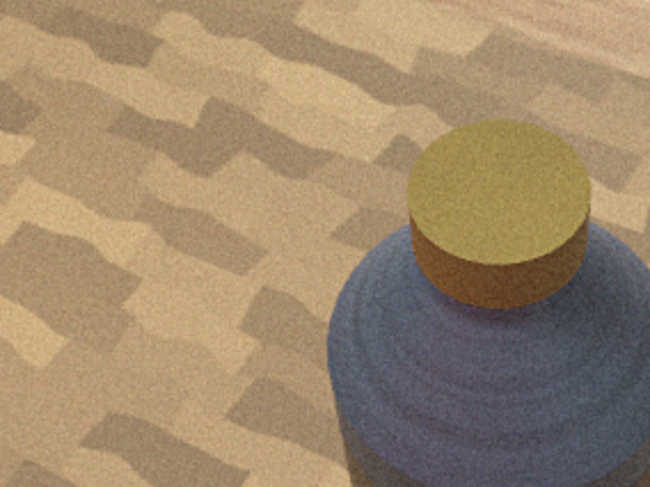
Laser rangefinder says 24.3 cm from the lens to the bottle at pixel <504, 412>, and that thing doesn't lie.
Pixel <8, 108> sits 46.6 cm from the camera.
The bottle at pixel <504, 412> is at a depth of 24.3 cm.
